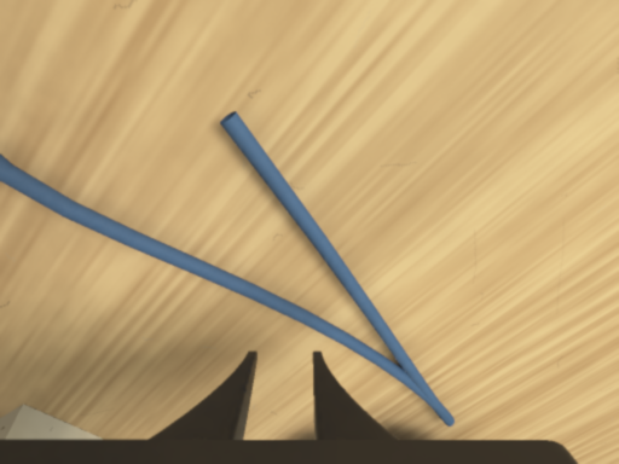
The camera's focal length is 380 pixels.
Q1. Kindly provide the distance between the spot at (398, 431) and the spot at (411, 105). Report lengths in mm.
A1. 231 mm

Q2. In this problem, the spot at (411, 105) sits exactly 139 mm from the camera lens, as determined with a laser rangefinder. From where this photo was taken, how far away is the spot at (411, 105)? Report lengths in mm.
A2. 139 mm

